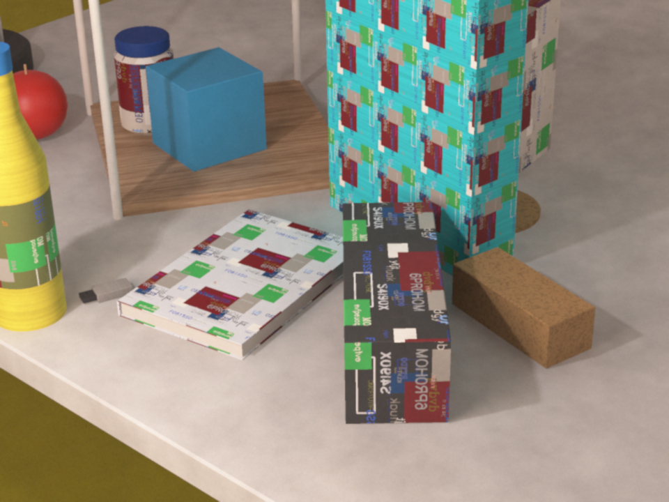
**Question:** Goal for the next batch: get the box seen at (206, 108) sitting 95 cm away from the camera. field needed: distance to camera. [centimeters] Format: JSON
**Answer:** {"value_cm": 126.8}

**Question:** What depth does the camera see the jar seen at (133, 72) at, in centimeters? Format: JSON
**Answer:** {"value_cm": 132.5}

